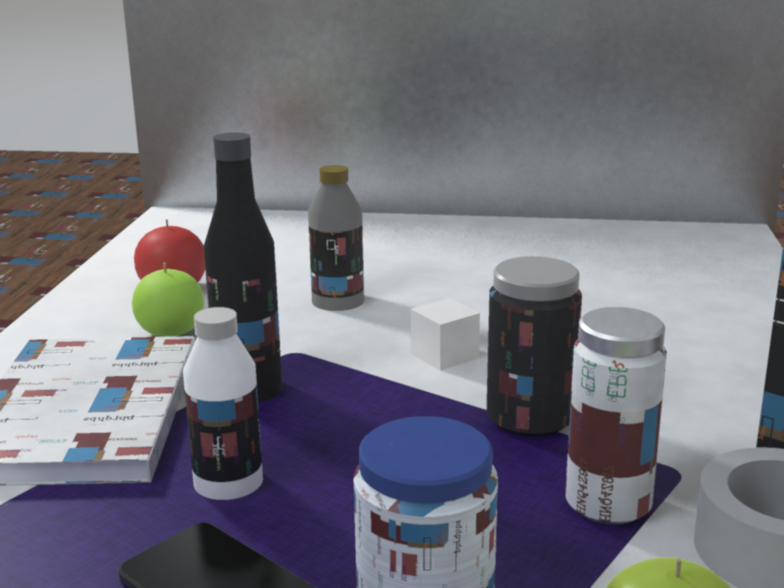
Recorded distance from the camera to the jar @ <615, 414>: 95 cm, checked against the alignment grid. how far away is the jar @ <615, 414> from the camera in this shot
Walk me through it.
Depth: about 95.0 cm (given)
No estimate is needed, so the answer is 95.0 cm.
